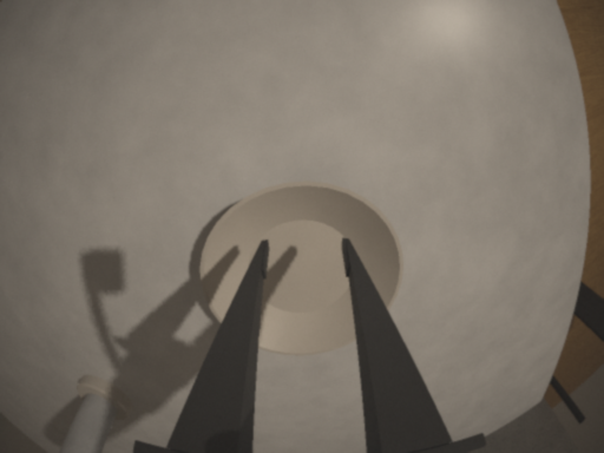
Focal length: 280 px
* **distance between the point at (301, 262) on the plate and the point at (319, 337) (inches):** 3
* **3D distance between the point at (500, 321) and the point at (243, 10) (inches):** 16
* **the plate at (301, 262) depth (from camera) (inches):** 9
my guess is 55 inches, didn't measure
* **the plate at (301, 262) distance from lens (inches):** 9
